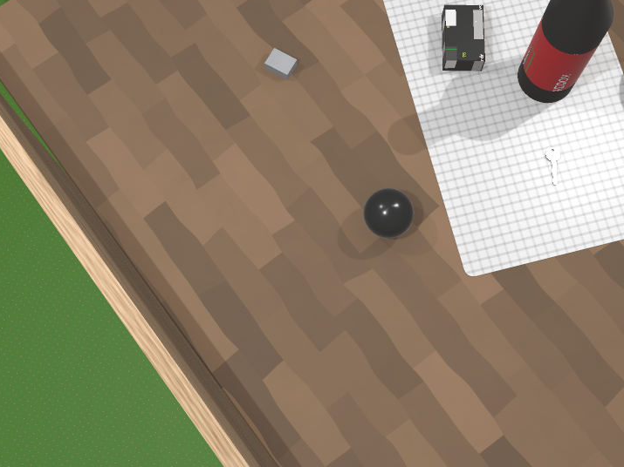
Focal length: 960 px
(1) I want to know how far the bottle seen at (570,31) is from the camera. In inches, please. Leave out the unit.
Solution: 43.3
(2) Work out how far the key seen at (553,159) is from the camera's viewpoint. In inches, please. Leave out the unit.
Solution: 49.5
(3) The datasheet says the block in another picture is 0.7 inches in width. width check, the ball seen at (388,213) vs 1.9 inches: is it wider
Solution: yes
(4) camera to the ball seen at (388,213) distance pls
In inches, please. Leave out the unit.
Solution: 46.2
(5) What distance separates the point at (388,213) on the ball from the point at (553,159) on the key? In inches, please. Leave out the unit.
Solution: 9.7
